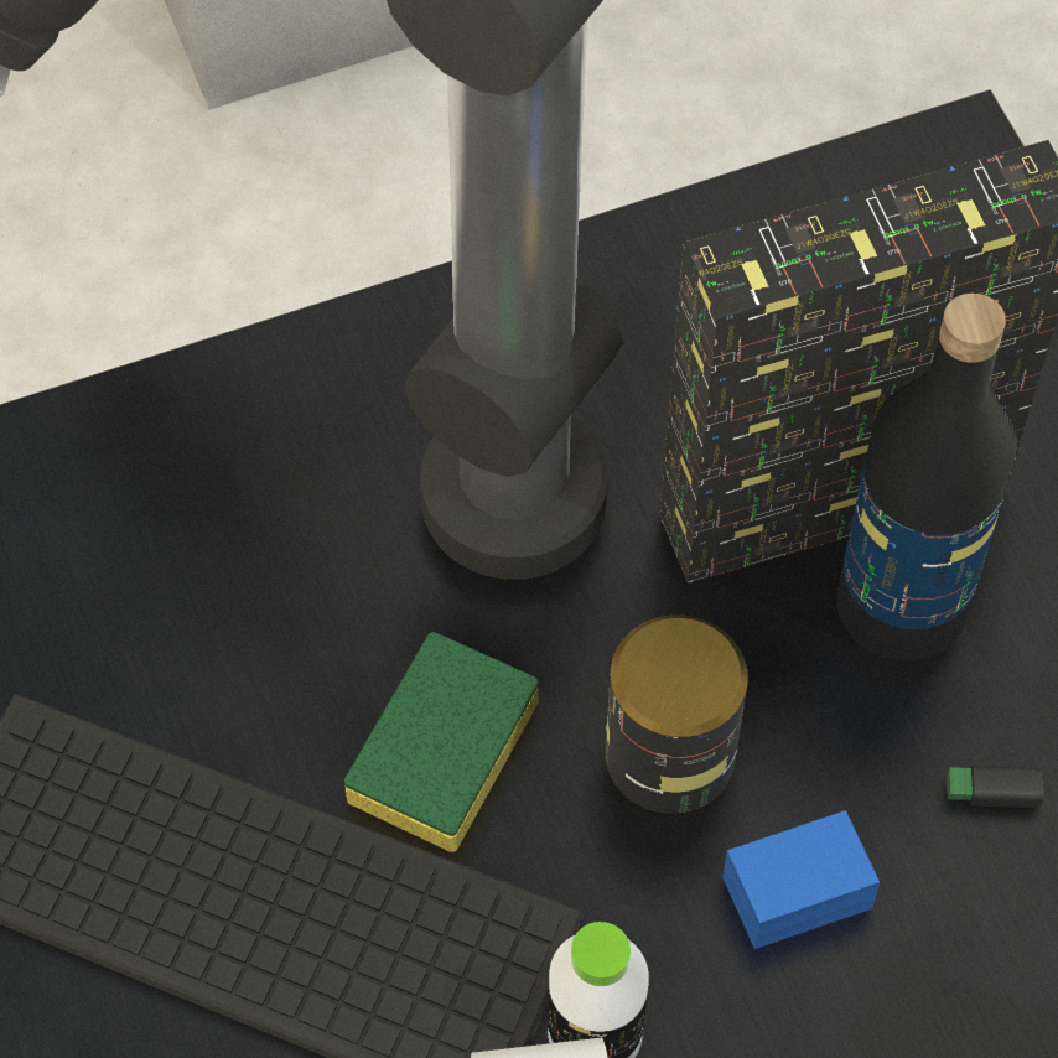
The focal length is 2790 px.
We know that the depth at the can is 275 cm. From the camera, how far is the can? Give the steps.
Depth ≈ 275.0 cm, as given
Answer: 275.0 cm
